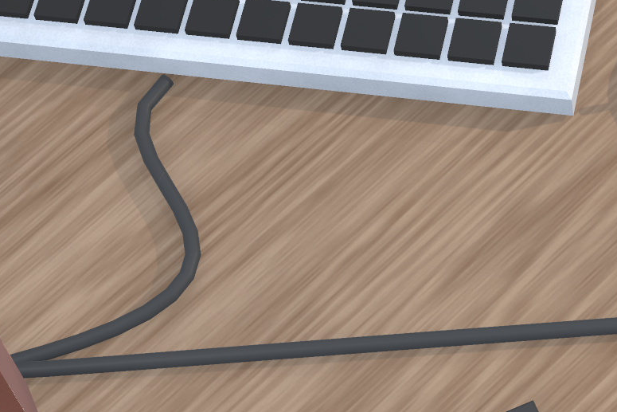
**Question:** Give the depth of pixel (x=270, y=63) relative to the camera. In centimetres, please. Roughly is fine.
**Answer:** 82 centimetres

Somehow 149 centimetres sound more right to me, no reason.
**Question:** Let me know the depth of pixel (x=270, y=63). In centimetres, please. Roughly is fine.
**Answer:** 82 centimetres

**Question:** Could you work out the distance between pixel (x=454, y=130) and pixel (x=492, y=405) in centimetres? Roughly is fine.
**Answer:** 11 centimetres

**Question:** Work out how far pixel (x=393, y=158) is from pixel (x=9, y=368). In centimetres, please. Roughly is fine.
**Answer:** 16 centimetres

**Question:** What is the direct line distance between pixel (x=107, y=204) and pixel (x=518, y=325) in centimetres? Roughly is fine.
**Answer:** 15 centimetres

